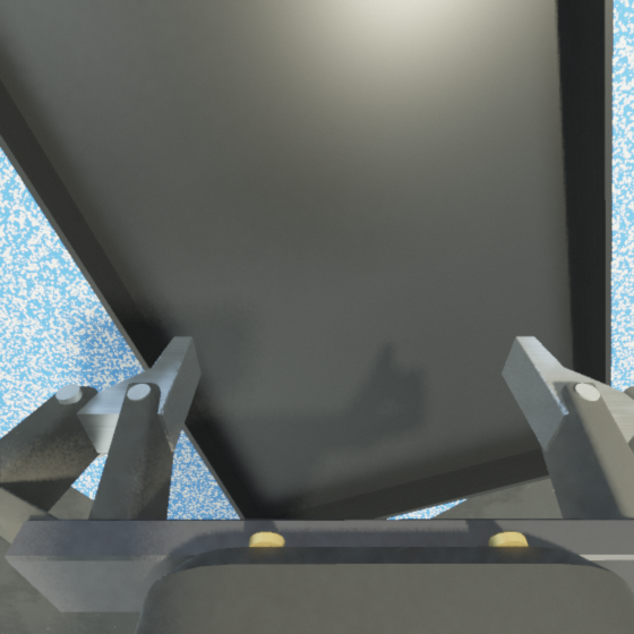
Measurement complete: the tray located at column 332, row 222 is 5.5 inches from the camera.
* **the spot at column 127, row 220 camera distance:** 5.4 inches
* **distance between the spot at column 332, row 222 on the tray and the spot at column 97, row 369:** 4.6 inches
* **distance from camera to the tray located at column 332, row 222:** 5.5 inches
